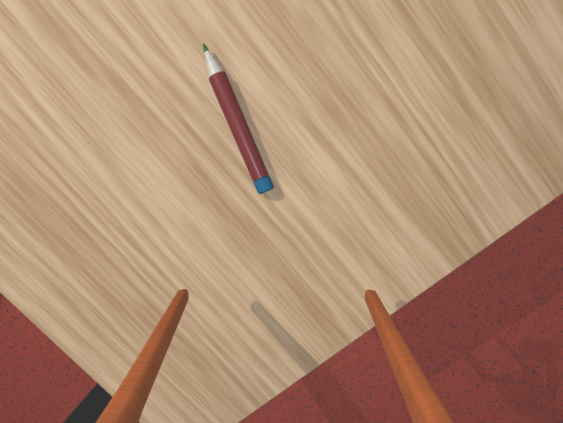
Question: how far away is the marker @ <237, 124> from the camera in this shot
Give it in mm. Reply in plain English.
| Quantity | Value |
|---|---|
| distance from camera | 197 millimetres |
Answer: The z-distance from the camera to the marker @ <237, 124> is 197 millimetres.

